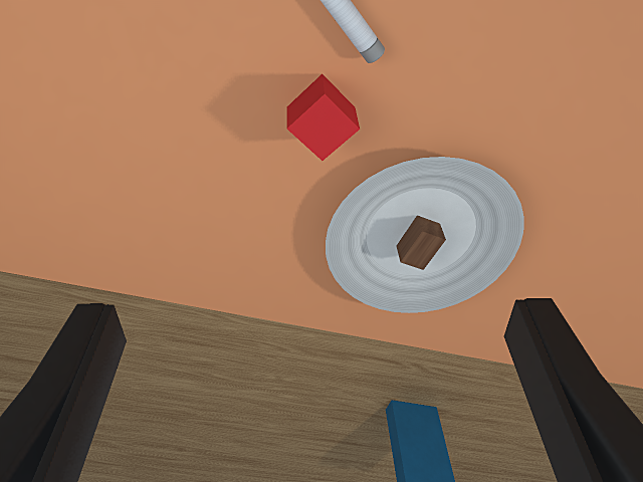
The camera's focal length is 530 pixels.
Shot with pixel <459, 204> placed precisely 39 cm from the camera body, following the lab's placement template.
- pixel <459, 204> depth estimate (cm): 39
